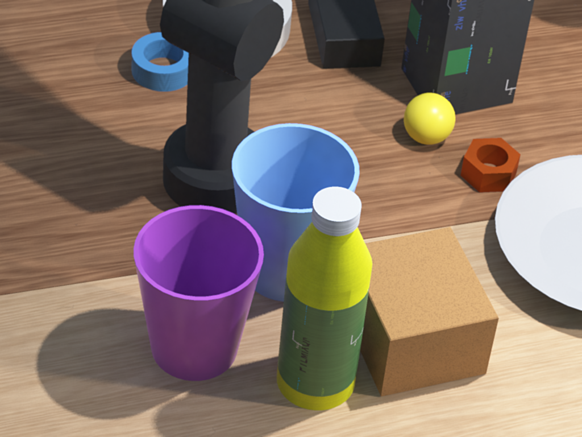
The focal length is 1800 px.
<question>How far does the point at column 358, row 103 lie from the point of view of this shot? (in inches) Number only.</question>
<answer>56.5</answer>
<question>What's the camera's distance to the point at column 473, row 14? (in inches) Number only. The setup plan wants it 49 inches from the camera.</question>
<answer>53.6</answer>
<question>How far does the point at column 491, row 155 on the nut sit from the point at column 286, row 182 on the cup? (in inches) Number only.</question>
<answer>7.5</answer>
